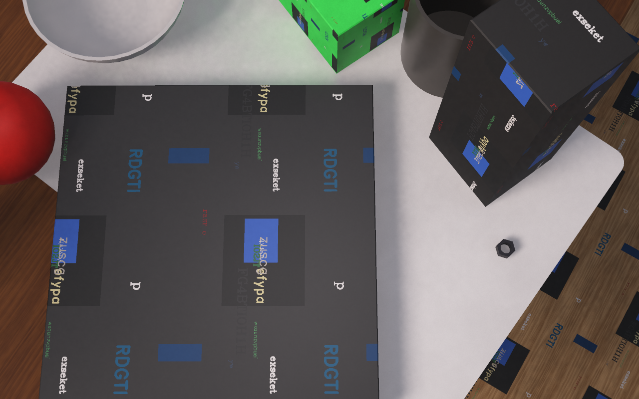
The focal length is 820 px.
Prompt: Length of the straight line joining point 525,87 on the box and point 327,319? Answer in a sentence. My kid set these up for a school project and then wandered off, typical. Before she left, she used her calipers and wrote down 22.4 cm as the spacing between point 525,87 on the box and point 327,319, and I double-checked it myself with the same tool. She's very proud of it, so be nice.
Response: The answer is 22.4 cm.

